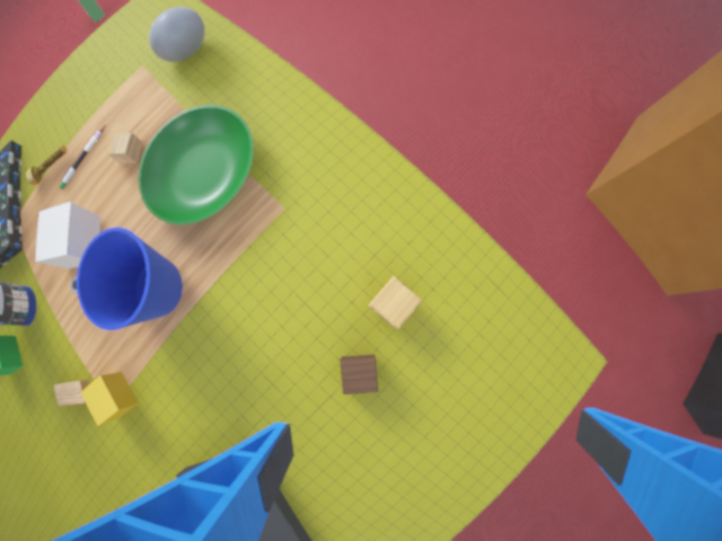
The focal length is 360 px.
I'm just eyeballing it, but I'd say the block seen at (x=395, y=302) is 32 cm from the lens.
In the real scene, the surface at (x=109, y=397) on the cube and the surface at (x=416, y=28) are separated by 134.6 cm, point to point.
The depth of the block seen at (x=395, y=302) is 27.8 cm.
